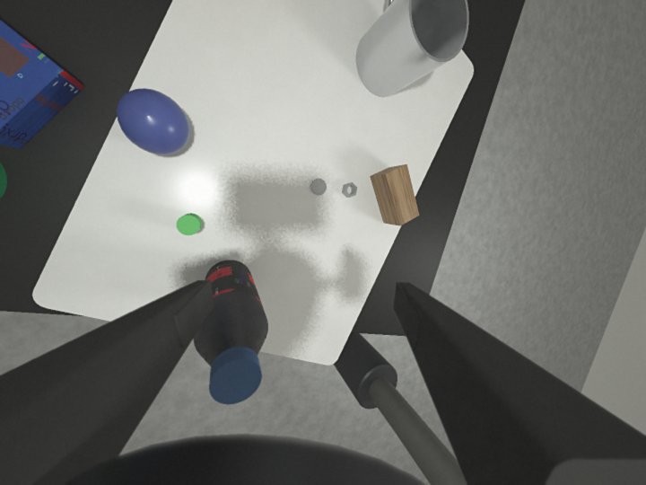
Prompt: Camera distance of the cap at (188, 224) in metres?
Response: Around 0.25 meters

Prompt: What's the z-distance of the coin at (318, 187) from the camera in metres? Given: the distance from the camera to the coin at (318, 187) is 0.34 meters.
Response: 0.34 meters

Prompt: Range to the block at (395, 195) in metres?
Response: Around 0.35 meters

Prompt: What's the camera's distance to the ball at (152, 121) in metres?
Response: Around 0.21 meters

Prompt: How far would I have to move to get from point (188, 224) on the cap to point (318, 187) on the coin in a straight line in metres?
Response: Around 0.18 meters

